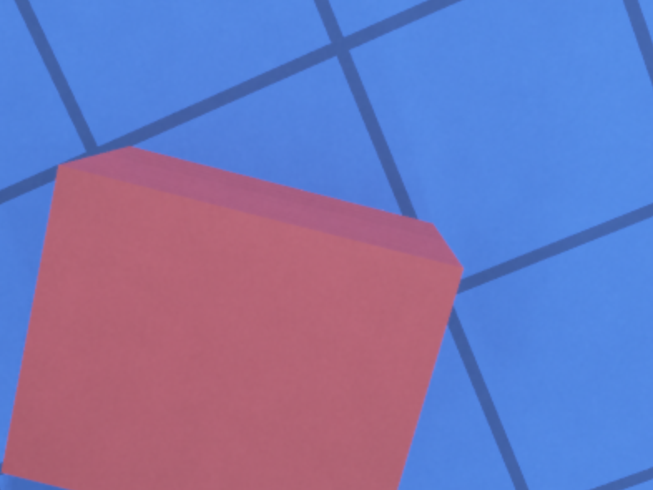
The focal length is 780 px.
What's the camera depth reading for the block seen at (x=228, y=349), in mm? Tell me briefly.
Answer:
Roughly 108 millimetres from the viewpoint.
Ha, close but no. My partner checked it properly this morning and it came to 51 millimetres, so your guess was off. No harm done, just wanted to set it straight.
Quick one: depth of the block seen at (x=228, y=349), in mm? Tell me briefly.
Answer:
From what you told me, 51 millimetres.
